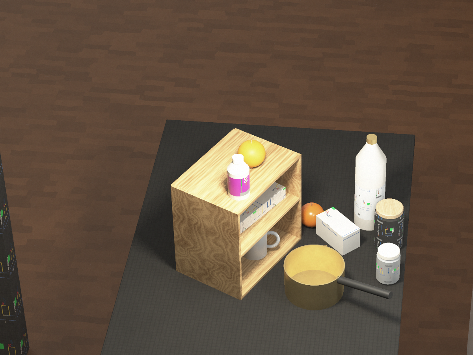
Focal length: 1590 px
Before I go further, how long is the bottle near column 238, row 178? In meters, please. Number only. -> 0.13
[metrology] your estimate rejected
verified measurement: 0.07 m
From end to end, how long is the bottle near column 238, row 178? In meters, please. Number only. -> 0.07
